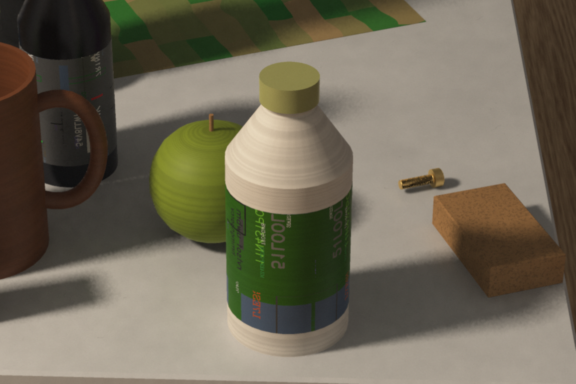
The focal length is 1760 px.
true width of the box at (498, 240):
50 millimetres
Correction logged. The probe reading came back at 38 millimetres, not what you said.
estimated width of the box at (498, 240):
38 millimetres
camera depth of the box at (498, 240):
744 millimetres
